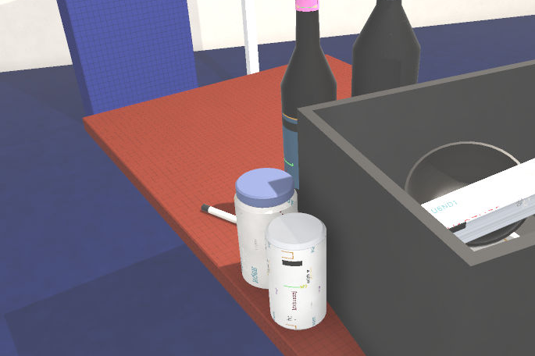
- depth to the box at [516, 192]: 564 millimetres
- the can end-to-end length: 132 millimetres
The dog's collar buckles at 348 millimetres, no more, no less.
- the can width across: 63 millimetres
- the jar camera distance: 644 millimetres
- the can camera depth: 601 millimetres
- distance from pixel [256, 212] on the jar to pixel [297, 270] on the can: 87 millimetres
